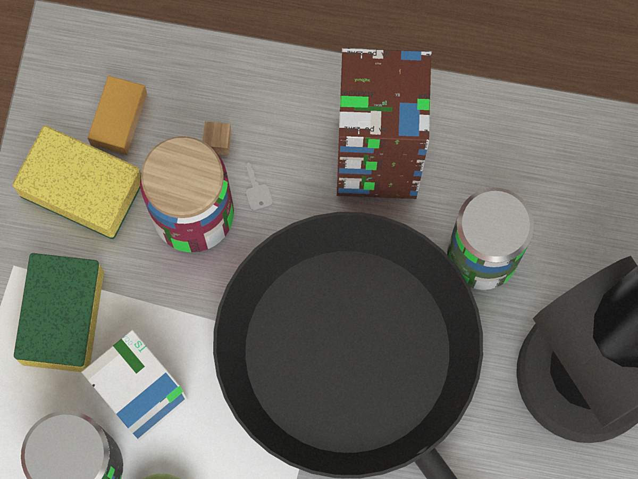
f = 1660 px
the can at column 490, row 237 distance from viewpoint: 1.4 meters
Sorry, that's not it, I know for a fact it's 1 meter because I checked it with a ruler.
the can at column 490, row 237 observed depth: 1 meter
